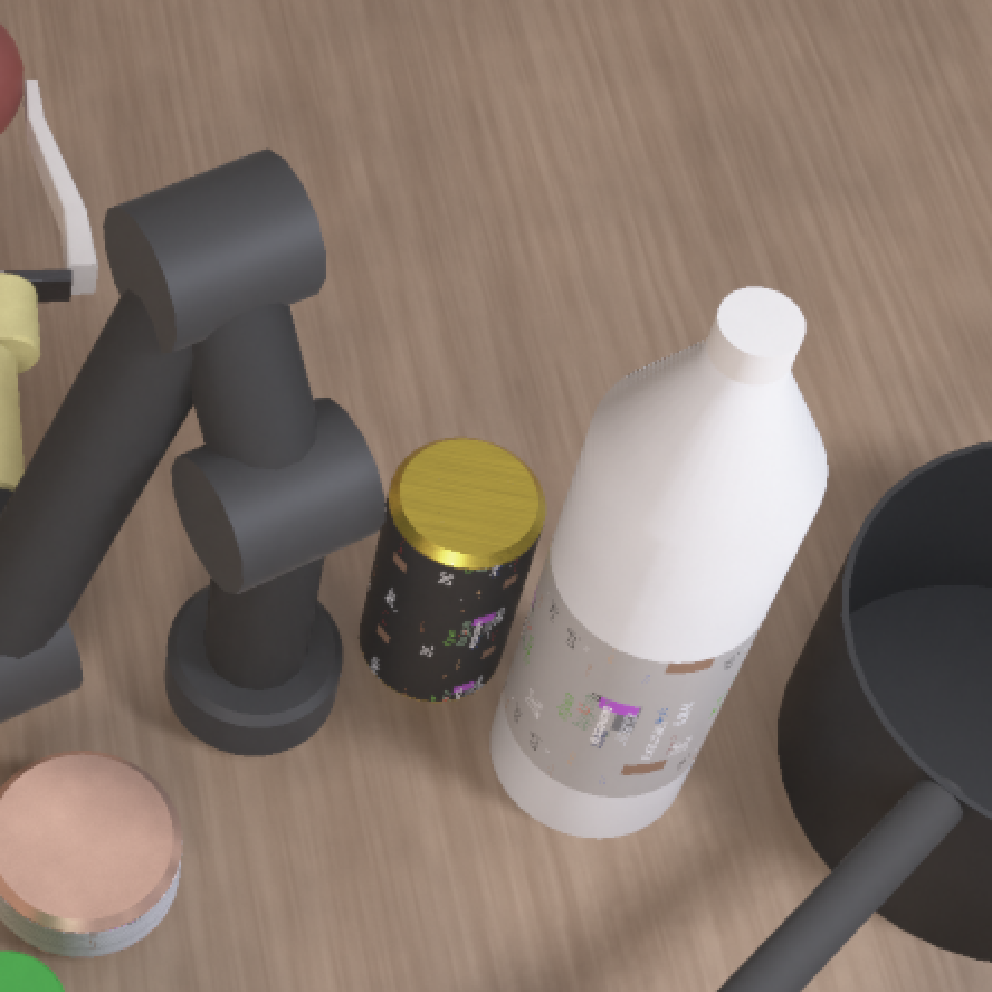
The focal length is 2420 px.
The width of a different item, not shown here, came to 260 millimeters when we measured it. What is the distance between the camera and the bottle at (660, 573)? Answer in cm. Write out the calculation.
Actual span ≈ 8.5 cm
Opposite edges: (562, 510), (767, 610)
Span in the image = √((767 - 562)² + (610 - 510)²) = 228 px
Distance = focal length · actual span / span in the image = 2420 · 8.5 / 228 = 90.2 cm
